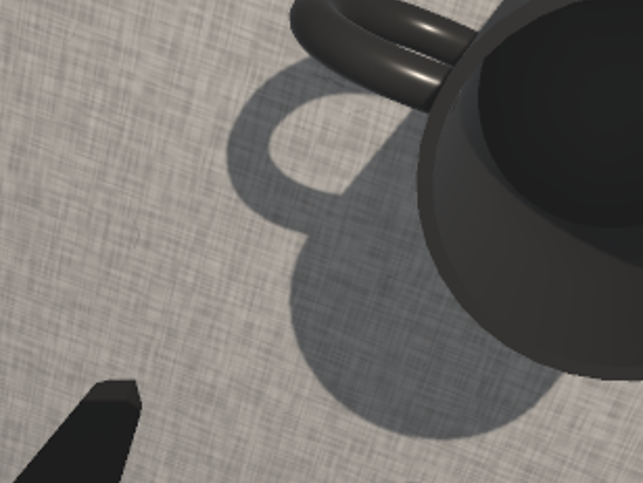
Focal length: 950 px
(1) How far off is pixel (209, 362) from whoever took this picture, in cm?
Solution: 29.4 cm
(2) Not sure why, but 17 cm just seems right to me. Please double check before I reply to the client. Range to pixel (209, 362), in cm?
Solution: 29.4 cm
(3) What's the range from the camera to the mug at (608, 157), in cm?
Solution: 23.7 cm
